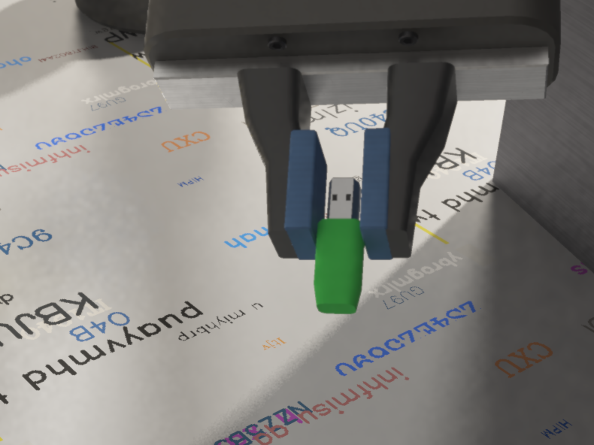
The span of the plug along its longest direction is 3.6 cm.
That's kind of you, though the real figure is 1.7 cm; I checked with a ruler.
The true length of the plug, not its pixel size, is 1.7 cm.
